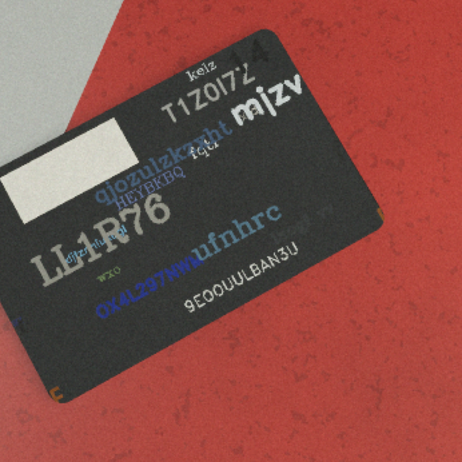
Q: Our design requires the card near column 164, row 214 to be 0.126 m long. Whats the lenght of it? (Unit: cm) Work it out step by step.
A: Depth ≈ 29.0 cm
Endpoints: (1, 302), (327, 121)
Size in pixels = sqrt((327 - 1)^2 + (302 - 121)^2) = 373 px
Focal length ≈ 1270 px
Real size = depth * size in pixels / focal length = 29.0 * 373 / 1270 = 8.5 cm
